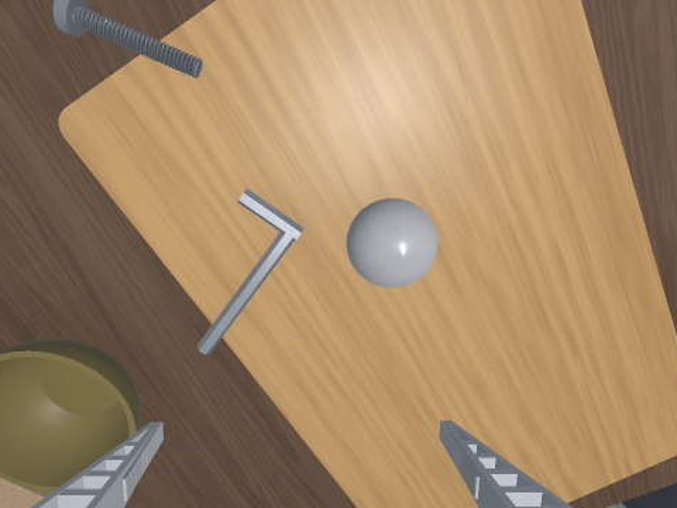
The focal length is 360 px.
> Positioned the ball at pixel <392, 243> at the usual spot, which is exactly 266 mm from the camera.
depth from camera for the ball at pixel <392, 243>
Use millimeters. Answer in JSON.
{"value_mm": 266}
